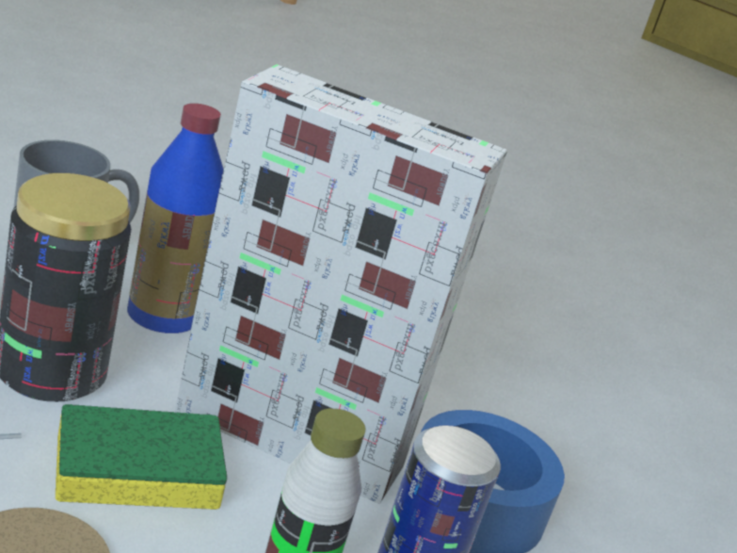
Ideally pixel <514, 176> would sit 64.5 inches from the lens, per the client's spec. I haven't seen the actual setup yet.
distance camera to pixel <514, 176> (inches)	57.3
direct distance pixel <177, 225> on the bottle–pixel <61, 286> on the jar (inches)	5.6
